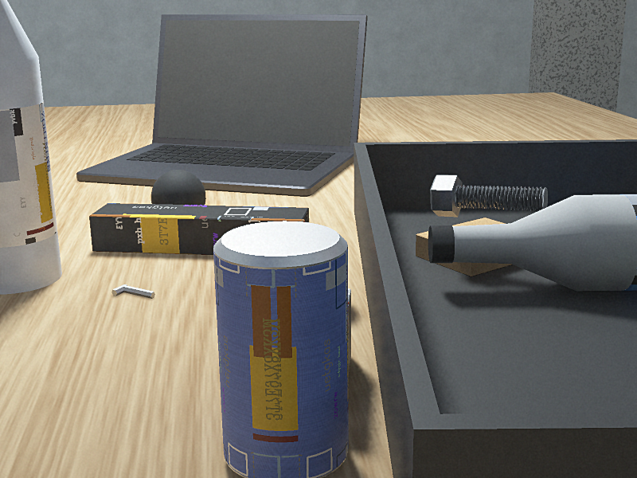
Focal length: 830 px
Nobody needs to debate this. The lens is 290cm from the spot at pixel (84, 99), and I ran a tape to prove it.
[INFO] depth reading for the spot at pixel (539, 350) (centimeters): 45.9
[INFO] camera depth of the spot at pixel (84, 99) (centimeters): 290
